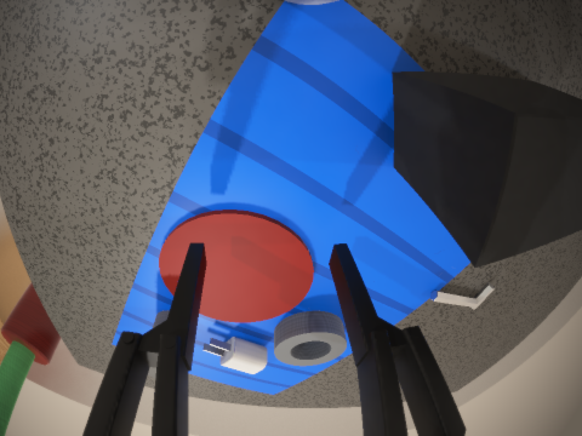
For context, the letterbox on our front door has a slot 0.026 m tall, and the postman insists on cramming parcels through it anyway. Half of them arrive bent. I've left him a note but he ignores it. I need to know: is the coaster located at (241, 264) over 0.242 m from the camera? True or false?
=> false
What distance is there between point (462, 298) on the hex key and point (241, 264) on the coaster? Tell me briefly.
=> 0.189 m or so.
